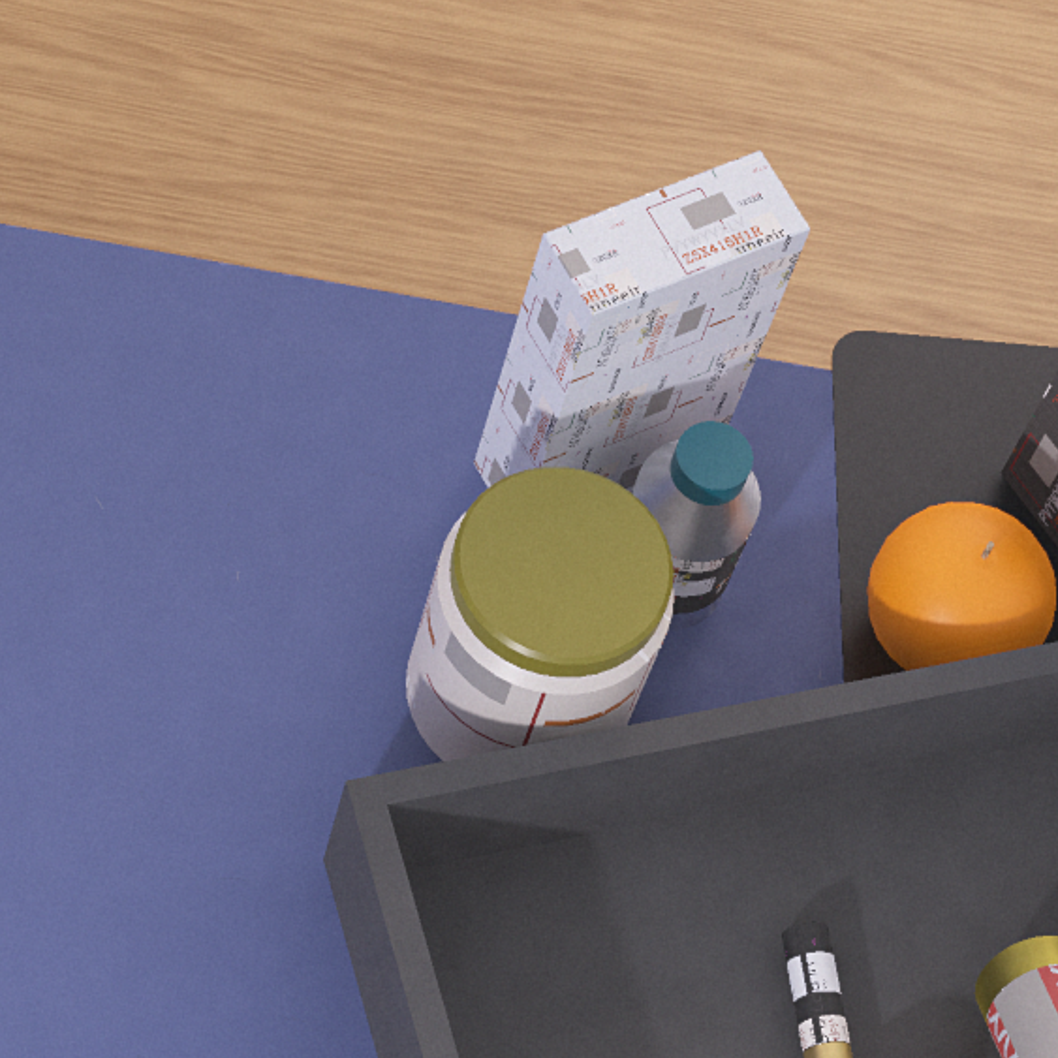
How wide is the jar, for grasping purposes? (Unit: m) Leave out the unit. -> 0.09
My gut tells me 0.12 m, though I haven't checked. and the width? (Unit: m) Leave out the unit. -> 0.09
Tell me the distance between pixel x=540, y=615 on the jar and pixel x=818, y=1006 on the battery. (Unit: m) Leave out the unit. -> 0.19
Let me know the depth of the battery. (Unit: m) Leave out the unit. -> 1.45
